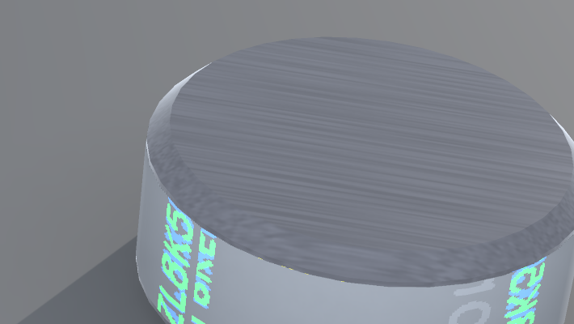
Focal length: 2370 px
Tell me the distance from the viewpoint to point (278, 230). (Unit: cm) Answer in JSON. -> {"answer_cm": 41.8}
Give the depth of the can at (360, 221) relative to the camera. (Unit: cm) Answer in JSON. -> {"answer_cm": 42.3}
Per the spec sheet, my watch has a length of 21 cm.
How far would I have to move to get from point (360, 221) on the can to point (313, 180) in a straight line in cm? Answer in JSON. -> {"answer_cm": 1.5}
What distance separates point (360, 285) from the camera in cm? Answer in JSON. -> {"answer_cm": 41.5}
